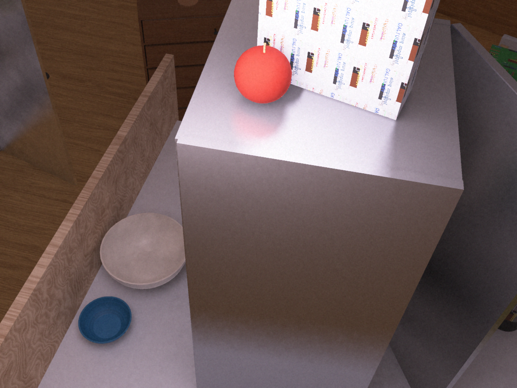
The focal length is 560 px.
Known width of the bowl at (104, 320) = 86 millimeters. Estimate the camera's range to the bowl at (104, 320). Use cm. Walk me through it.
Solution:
Real span = 8.6 cm (from the question)
Endpoints: (80, 332), (129, 307)
Span in pixels = √((129 - 80)² + (332 - 307)²) = 55 px
Depth = focal length × real span / span in pixels = 560 × 8.6 / 55 = 87.6 cm
